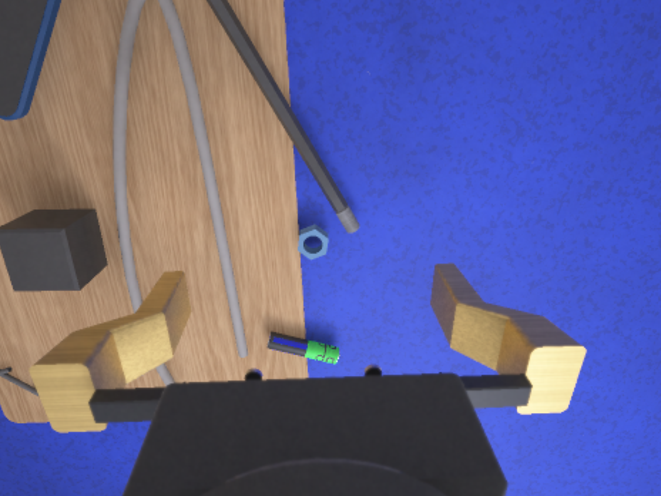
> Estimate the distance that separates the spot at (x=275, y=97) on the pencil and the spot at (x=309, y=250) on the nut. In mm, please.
84 millimetres
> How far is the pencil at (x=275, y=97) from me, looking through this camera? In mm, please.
206 millimetres
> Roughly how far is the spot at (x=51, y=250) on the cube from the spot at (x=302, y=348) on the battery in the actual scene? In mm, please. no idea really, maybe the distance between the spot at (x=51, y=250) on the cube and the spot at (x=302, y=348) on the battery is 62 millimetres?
144 millimetres
